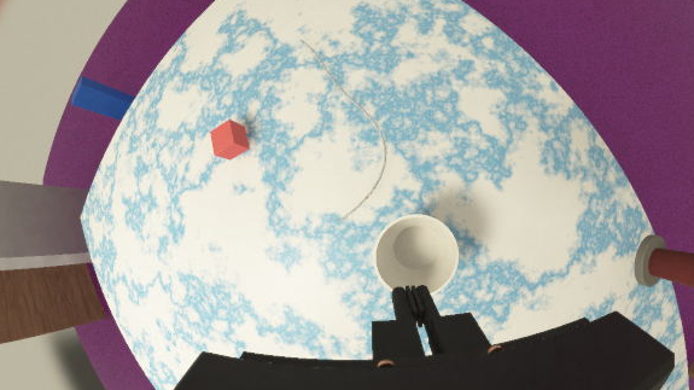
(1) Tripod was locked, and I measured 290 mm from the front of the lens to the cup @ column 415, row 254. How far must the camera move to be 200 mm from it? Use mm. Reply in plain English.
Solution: That comes to 90 mm.
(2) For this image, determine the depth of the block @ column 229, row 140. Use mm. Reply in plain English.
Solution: That's 322 mm.
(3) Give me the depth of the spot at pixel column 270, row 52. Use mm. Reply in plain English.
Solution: It's 362 mm away.
